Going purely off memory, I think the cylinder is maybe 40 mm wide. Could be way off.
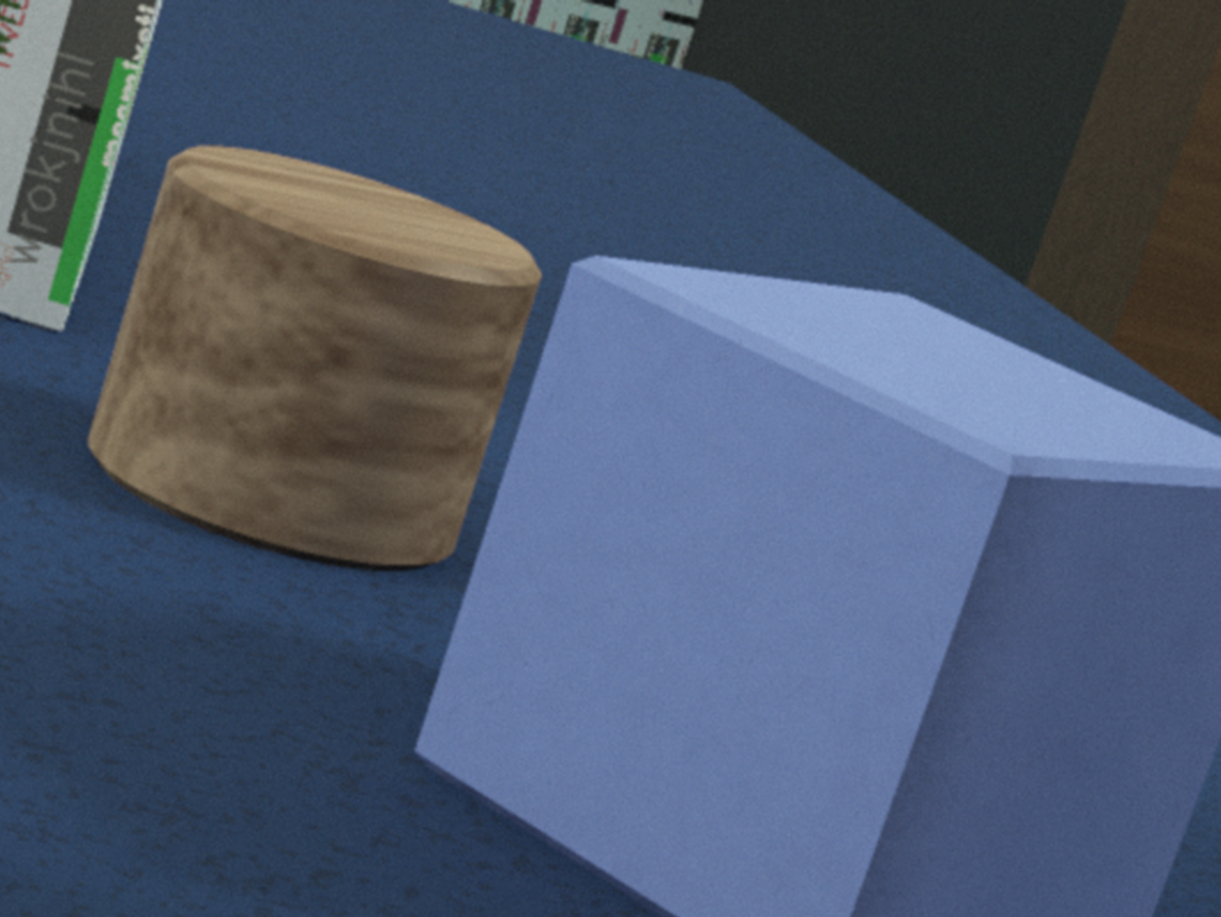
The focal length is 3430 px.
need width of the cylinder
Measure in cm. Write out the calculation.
Depth ≈ 37.3 cm
Opposite edges: (127, 307), (493, 417)
Size in pixels = √((493 − 127)² + (417 − 307)²) = 382 px
Actual size = depth × size in pixels ÷ focal length = 37.3 × 382 ÷ 3430 = 4.2 cm
